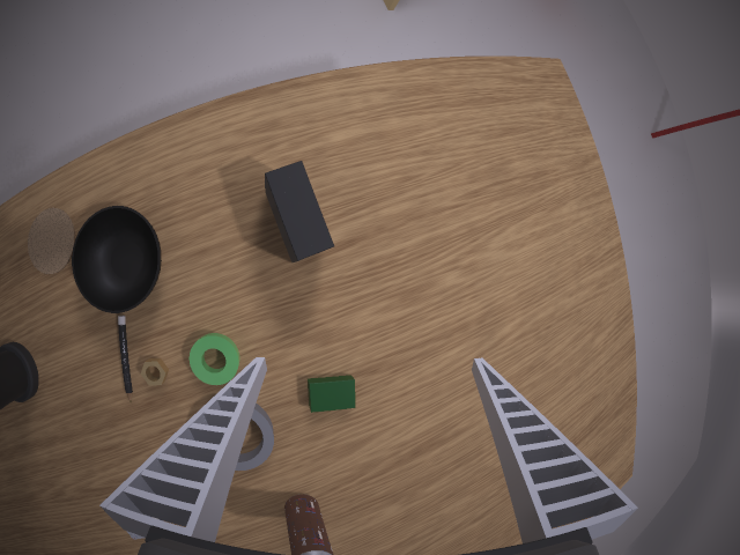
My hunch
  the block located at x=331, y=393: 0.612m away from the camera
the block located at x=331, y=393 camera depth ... 0.431m
